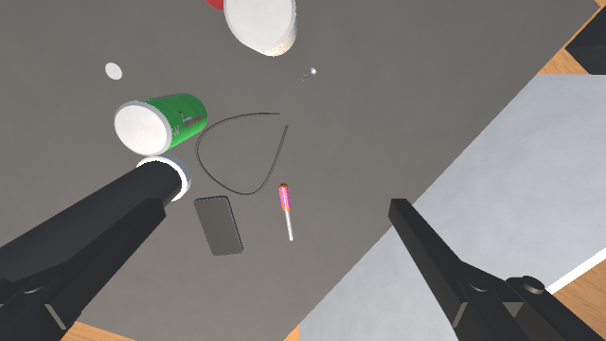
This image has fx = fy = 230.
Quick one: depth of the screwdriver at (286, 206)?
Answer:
433mm
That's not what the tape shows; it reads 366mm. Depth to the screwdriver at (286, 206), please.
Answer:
366mm
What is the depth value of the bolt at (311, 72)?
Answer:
294mm
